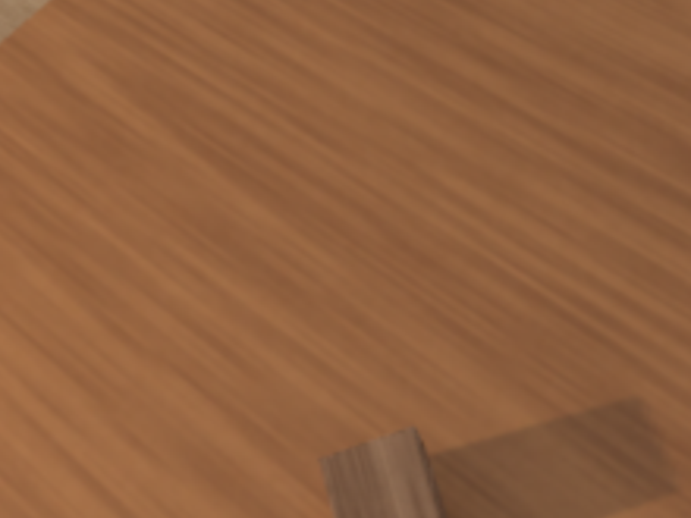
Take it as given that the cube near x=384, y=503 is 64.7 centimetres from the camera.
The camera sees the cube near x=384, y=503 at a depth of 64.7 centimetres.
